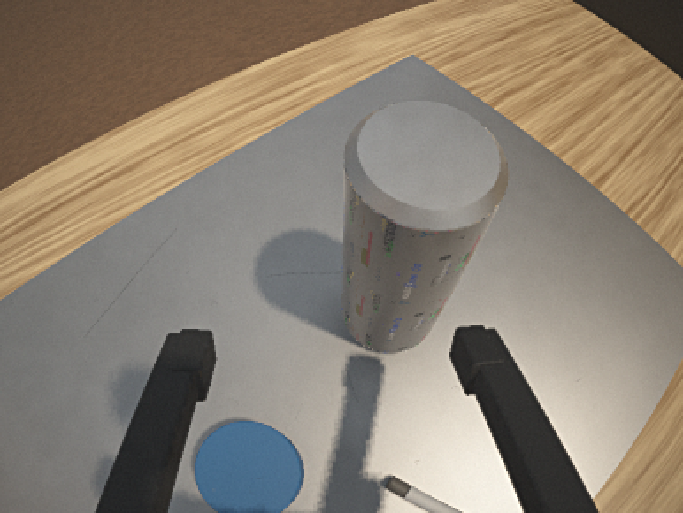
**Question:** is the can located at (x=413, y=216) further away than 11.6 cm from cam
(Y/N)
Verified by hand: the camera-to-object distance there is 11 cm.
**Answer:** N.

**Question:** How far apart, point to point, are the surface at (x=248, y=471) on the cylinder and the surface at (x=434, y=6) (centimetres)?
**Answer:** Around 42.3 cm.

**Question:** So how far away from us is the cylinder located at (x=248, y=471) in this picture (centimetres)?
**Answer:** Around 17 cm.

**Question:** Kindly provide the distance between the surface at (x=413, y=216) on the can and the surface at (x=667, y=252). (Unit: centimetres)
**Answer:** Around 24.8 cm.

